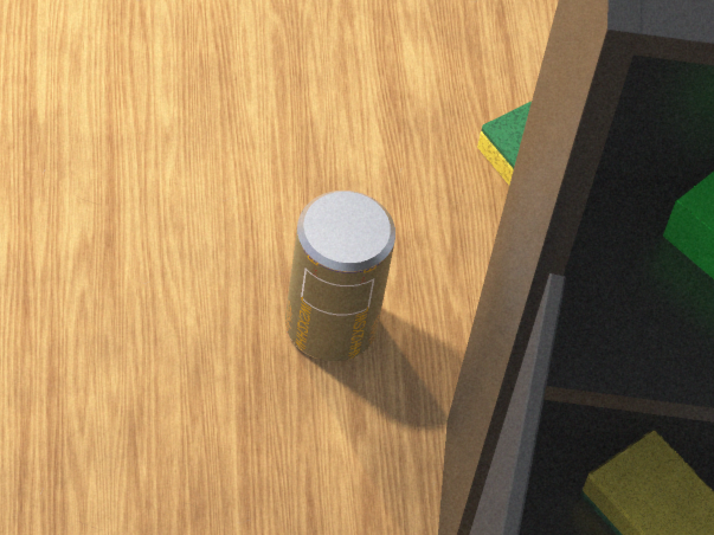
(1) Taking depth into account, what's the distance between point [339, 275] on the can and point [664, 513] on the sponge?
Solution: Close to 0.266 metres.
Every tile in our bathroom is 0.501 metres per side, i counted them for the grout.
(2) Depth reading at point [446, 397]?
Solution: Close to 1.534 metres.
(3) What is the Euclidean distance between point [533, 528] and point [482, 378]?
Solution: It comes to 0.203 metres.
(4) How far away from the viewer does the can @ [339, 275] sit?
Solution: Approximately 1.446 metres.
